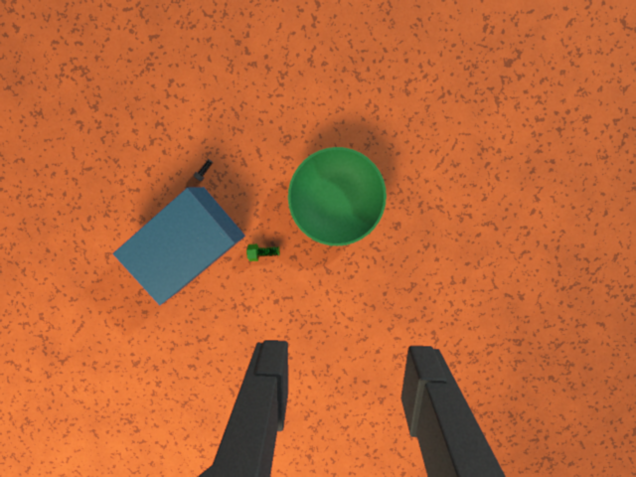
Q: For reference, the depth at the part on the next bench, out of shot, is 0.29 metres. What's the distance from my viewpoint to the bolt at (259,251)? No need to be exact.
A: ~0.41 metres
